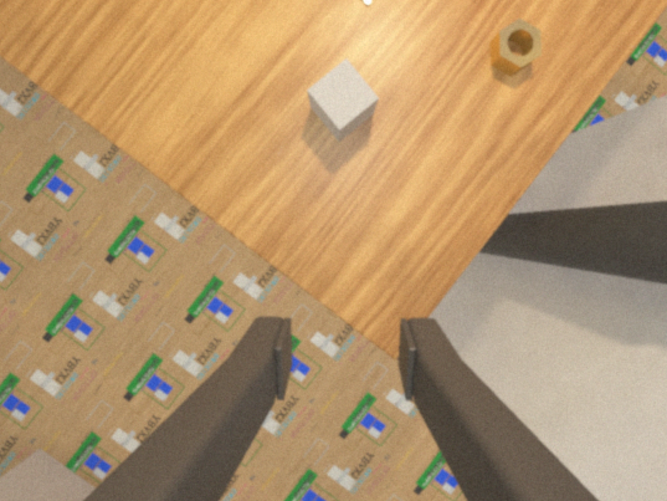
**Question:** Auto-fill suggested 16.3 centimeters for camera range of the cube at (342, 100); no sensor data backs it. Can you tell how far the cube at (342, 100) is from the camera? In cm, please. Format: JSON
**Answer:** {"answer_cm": 29.2}

